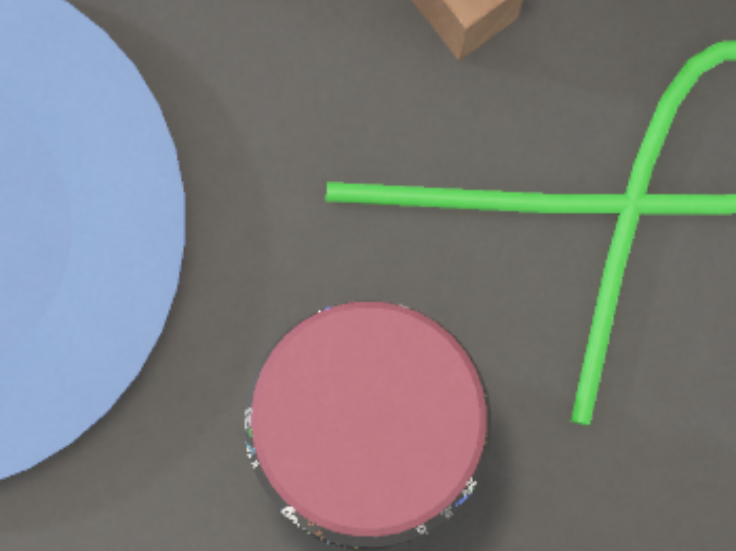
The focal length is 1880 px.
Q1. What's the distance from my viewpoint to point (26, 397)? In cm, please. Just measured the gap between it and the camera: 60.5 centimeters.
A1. 60.5 centimetres

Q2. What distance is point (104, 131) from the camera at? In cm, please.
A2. 61.9 centimetres

